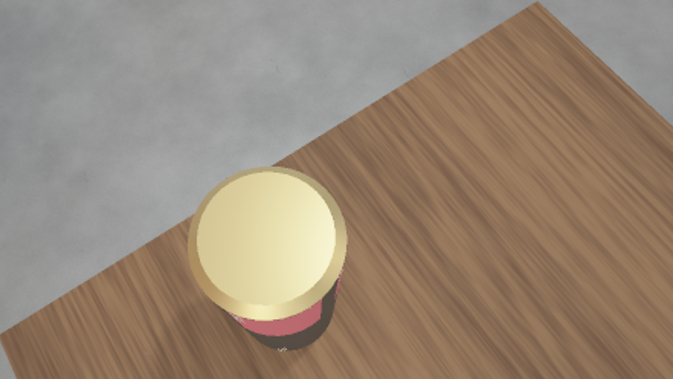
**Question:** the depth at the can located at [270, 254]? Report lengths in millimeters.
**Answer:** Roughly 160 millimetres

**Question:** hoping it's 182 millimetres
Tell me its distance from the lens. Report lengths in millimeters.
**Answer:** Roughly 160 millimetres

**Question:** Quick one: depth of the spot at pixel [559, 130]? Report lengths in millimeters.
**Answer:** Roughly 335 millimetres

